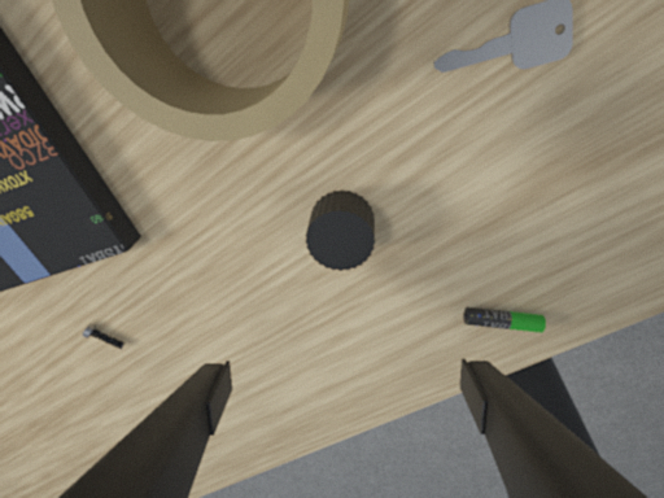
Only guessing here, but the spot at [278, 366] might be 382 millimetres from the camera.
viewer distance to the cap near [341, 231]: 205 millimetres
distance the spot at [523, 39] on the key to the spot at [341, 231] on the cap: 110 millimetres
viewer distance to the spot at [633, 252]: 226 millimetres
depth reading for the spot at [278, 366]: 290 millimetres
